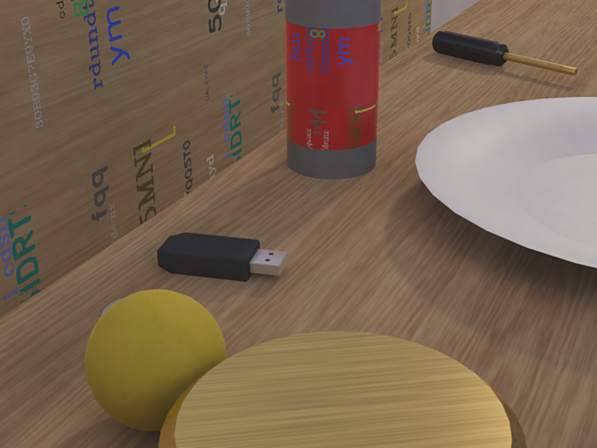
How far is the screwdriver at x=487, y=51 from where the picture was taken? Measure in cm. Around 61.3 cm.
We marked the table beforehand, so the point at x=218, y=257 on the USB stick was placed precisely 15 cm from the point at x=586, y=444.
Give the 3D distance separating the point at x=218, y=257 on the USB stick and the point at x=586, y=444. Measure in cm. 15 cm.
